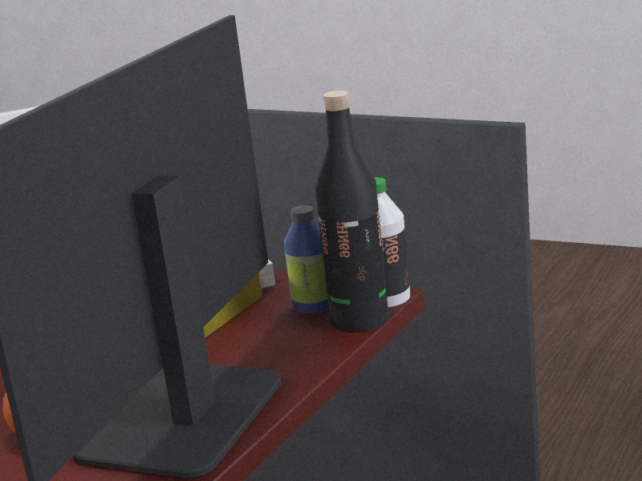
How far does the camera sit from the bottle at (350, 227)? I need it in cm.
135.4

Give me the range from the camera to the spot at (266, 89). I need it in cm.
424

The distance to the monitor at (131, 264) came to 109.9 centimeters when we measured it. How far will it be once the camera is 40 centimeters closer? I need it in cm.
69.9

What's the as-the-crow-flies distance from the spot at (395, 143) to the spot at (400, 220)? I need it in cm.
42.5

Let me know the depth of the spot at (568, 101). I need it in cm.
362

